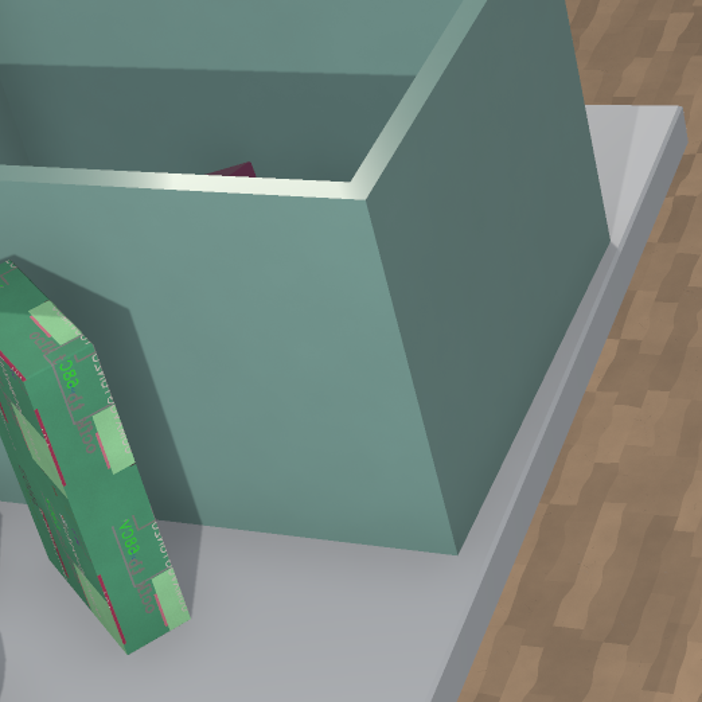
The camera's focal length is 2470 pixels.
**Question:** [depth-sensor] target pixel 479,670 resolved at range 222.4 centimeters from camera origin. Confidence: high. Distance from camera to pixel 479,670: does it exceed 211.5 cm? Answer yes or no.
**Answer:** yes

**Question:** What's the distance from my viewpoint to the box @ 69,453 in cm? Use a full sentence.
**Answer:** Seen from the camera, the box @ 69,453 lies at a depth of 115 cm.

